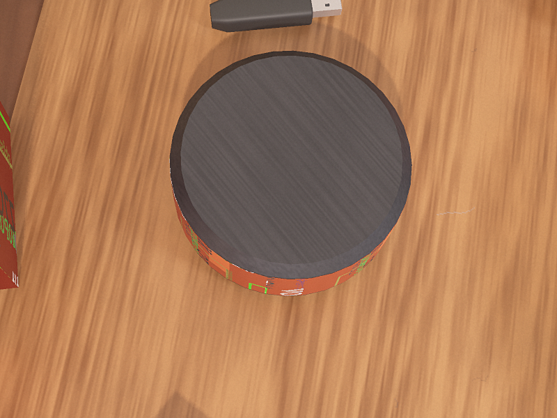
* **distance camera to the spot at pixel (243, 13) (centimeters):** 37.6
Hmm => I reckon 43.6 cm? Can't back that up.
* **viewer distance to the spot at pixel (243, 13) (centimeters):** 37.6
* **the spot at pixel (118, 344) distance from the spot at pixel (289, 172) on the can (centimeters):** 8.8
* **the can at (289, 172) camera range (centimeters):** 33.1
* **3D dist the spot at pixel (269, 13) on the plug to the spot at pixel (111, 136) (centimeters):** 7.8
